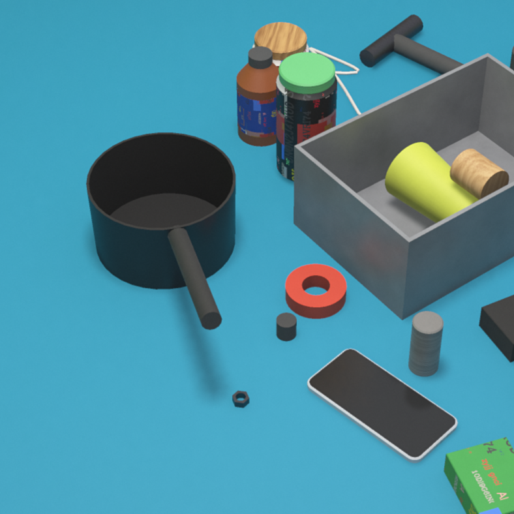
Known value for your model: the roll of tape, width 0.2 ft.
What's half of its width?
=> 0.1 ft
